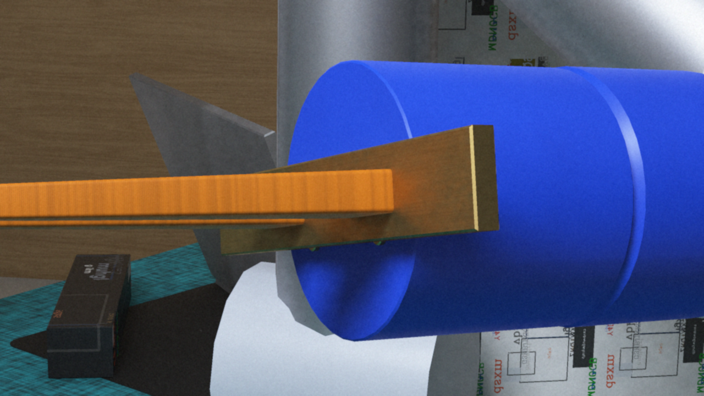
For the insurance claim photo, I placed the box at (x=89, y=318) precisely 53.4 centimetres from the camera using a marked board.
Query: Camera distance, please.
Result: 53.4 centimetres
